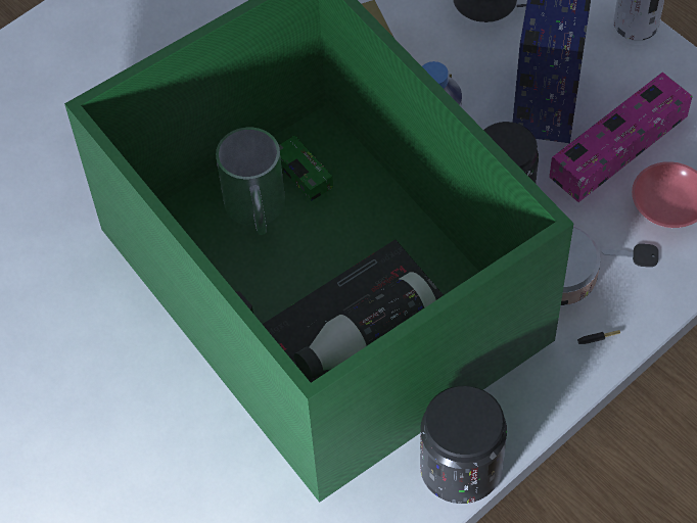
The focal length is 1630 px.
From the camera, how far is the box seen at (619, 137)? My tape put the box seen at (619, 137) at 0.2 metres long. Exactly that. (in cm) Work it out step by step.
Physical span = 20.0 cm (your figure)
Opposite edges: (558, 185), (682, 88)
Apparent span = √((682 − 558)² + (185 − 88)²) = 157 px
Distance = focal length × physical span ÷ apparent span = 1630 × 20.0 ÷ 157 = 207.6 cm
